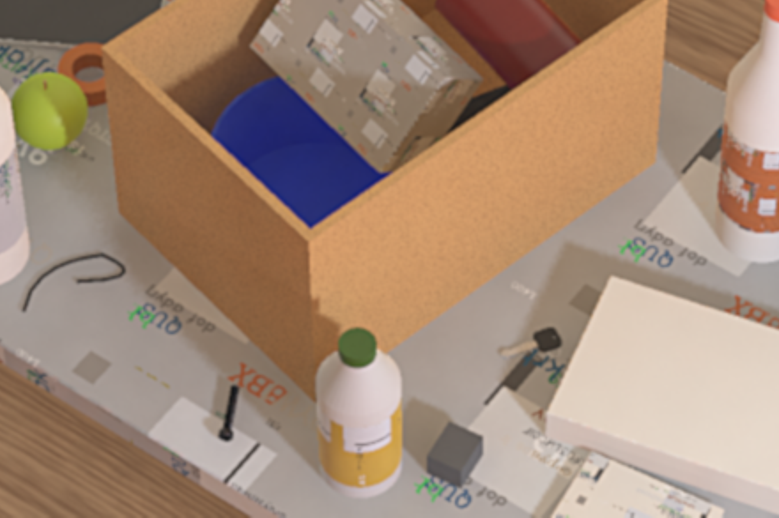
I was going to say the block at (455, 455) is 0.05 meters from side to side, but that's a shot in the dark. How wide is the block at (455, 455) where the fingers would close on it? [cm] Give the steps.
Distance: about 311.6 cm
Edge pixels: (436, 443), (474, 466)
Apparent size = sqrt((474 - 436)^2 + (466 - 443)^2) = 44 px
Focal length: about 3900 px
Actual size = distance * apparent size / focal length = 311.6 * 44 / 3900 = 3.5 cm
